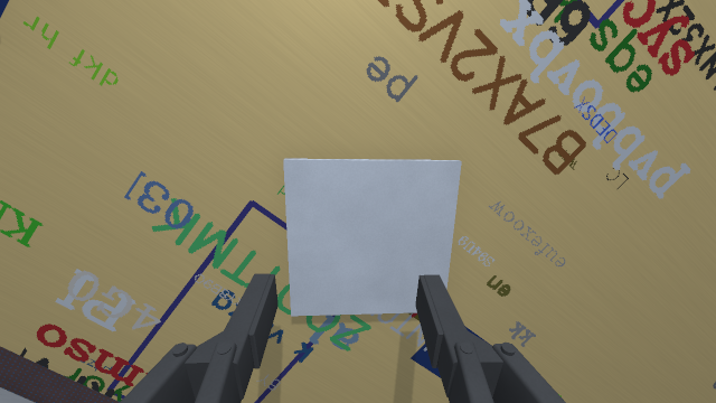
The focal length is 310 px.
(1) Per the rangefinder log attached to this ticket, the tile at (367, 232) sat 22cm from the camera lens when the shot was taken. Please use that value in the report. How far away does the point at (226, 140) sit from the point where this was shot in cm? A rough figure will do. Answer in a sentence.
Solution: In camera coordinates, the point at (226, 140) has a depth of 20cm.
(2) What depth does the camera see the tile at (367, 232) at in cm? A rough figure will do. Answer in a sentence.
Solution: The tile at (367, 232) has a depth from the camera of 22cm.
